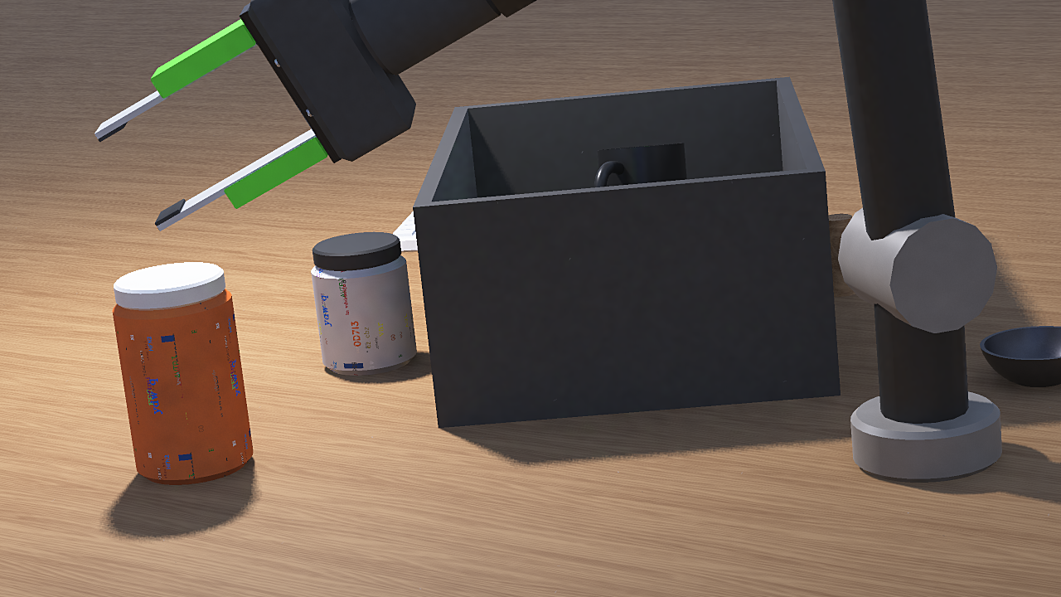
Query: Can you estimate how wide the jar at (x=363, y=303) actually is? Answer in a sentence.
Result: The true width of the jar at (x=363, y=303) is 0.08 meters.
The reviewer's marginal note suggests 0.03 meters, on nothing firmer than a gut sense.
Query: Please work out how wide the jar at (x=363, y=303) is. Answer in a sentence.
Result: The jar at (x=363, y=303) has a width of 0.08 meters.
